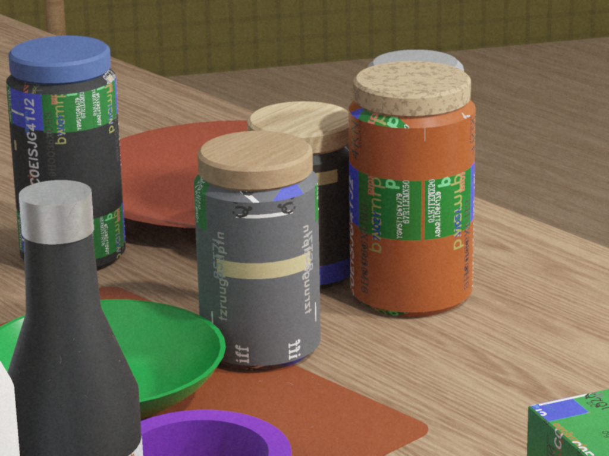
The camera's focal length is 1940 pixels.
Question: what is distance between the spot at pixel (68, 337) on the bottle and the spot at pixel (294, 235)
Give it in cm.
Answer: 34

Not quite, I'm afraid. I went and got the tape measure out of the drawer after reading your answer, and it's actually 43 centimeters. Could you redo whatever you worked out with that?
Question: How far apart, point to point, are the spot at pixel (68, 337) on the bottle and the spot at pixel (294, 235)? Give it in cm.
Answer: 43

